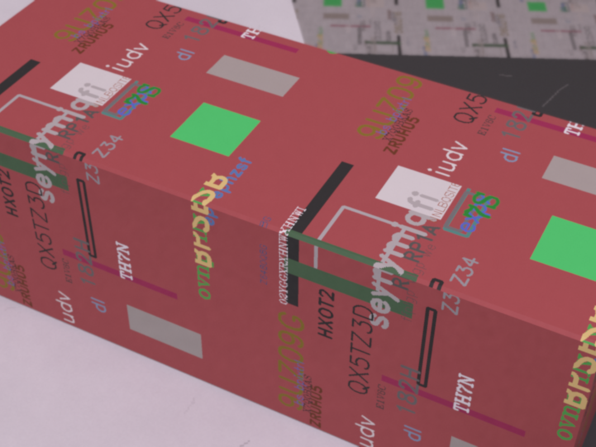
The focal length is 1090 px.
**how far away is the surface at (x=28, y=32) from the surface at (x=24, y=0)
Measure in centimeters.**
15.4

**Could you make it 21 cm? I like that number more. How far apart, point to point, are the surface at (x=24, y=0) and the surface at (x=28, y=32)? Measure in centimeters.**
15.4

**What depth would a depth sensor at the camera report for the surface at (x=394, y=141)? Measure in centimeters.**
28

